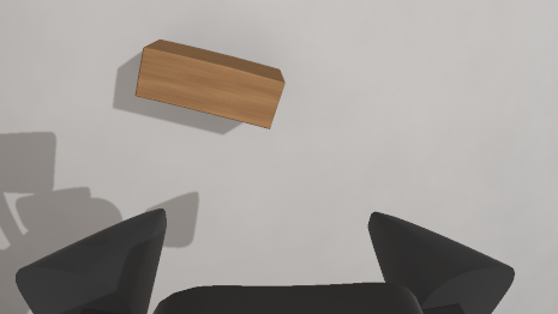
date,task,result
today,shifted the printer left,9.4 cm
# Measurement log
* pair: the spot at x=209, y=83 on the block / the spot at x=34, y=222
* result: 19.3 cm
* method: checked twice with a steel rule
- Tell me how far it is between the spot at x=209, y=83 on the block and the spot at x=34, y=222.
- 19.3 cm.
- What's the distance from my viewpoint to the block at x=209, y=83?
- Around 14.4 cm.
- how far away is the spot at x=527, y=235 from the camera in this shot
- Around 25.7 cm.
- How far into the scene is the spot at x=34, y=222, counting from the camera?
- Around 20.8 cm.
